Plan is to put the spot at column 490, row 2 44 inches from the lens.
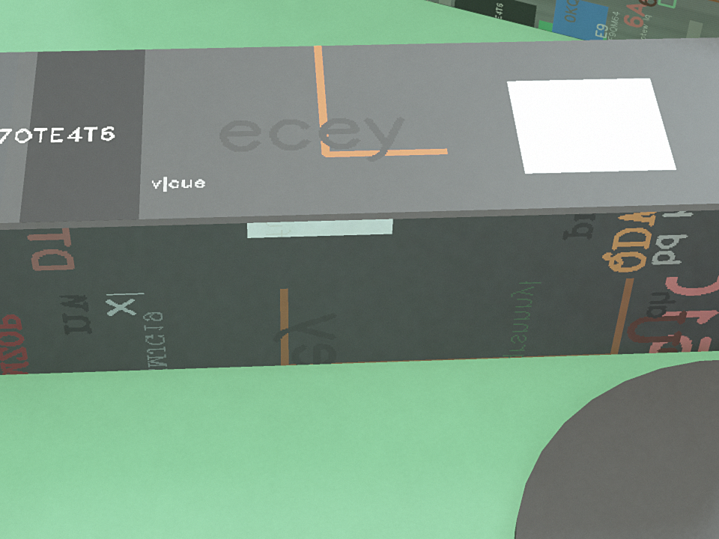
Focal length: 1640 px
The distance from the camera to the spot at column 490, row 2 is 15 inches.
